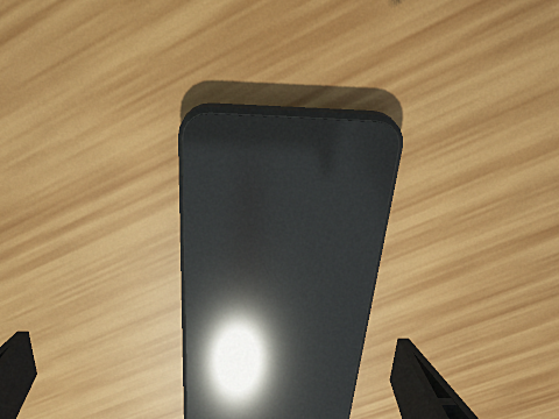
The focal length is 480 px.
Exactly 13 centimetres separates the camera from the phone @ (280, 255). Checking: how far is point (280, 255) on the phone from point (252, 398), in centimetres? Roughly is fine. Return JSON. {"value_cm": 5}
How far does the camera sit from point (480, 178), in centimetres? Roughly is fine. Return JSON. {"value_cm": 13}
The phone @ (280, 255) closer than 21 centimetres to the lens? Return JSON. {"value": true}
